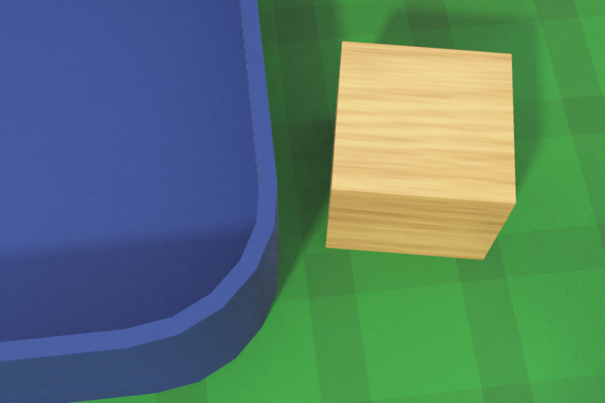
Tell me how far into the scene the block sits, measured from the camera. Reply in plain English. The depth is 22.2 cm.
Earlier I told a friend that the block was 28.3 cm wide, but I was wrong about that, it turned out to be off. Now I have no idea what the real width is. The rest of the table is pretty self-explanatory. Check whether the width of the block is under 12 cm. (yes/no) Yes.
